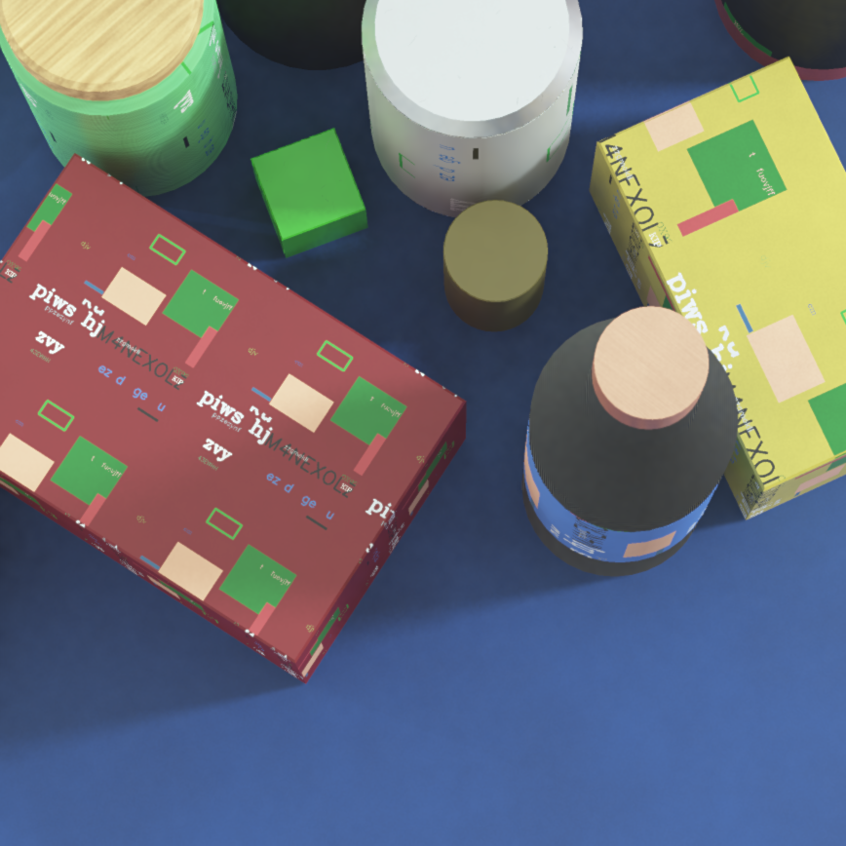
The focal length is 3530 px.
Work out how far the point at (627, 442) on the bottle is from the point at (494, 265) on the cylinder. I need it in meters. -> A straight line from the point at (627, 442) on the bottle to the point at (494, 265) on the cylinder would be 0.162 m long.
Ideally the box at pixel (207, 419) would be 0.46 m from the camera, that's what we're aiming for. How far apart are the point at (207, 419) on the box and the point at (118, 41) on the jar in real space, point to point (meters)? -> Taking depth into account, the point at (207, 419) on the box and the point at (118, 41) on the jar are 0.121 m apart.
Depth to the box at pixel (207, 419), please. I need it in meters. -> Seen from the camera, the box at pixel (207, 419) lies at a depth of 1.076 m.
